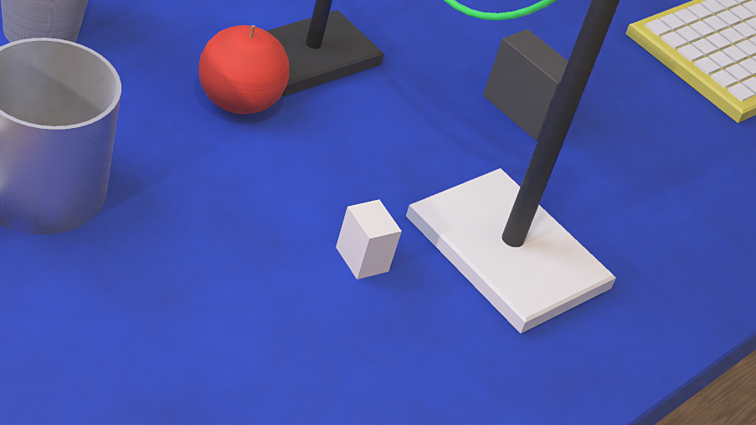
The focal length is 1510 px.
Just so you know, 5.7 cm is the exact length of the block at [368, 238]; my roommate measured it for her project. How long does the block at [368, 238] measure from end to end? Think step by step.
Physical size = 5.7 cm (given)
No estimate is needed, so the answer is 5.7 cm.
